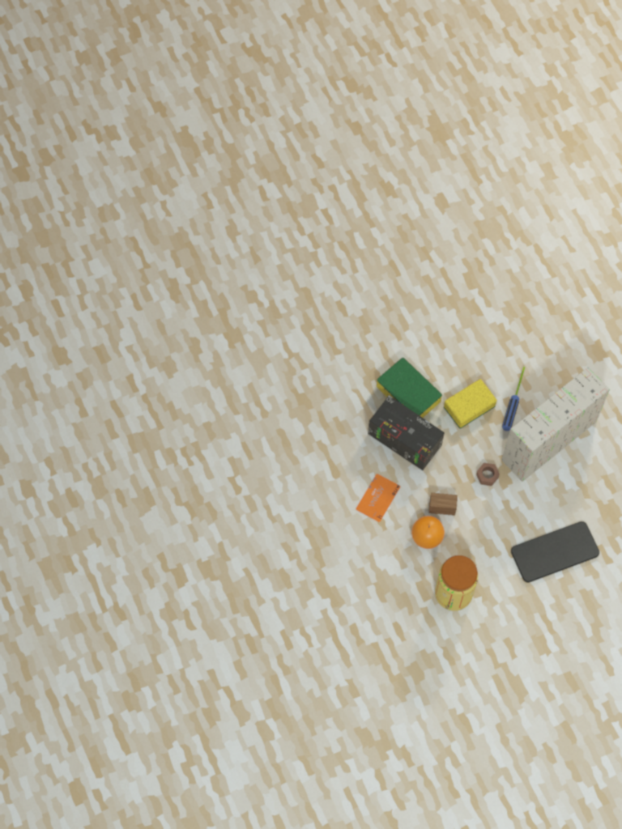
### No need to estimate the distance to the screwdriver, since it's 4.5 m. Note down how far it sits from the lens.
4.5 m.

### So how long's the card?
Approx. 0.11 m.

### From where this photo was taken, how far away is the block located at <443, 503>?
Approx. 4.36 m.

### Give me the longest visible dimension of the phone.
Approx. 0.21 m.

